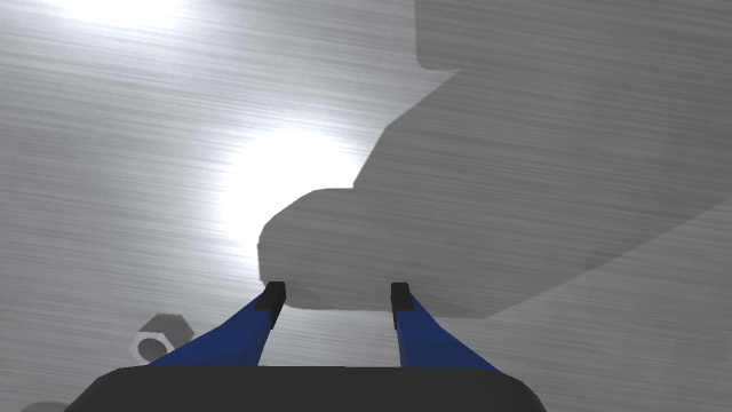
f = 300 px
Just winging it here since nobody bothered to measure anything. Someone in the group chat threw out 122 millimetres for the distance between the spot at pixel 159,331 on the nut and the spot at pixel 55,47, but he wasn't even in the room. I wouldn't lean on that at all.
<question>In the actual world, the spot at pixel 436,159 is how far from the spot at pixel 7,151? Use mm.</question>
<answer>~145 millimetres</answer>
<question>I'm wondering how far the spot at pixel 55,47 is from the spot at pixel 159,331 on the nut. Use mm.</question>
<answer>~99 millimetres</answer>
